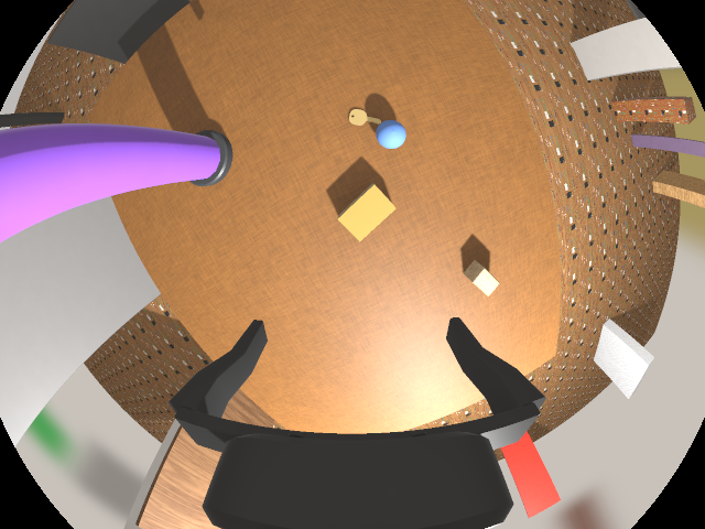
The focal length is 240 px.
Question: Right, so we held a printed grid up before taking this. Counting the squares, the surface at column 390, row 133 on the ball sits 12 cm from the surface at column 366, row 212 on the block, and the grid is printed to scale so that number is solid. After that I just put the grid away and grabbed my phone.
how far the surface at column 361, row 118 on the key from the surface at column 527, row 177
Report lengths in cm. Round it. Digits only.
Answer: 33

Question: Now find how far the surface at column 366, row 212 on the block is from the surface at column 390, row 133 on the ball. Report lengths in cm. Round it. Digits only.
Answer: 12

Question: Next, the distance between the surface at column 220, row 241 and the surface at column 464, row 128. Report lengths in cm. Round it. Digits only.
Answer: 47

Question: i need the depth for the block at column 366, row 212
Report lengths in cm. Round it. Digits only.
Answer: 35

